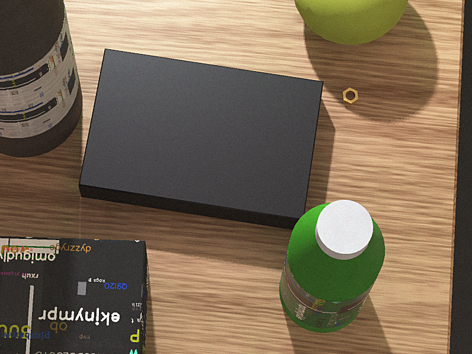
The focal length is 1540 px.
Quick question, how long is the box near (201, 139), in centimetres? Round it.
It measures roughly 14 centimetres.

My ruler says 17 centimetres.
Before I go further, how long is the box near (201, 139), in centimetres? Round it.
The stated value is 17 centimetres.

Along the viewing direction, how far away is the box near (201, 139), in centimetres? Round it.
117 centimetres from the camera.

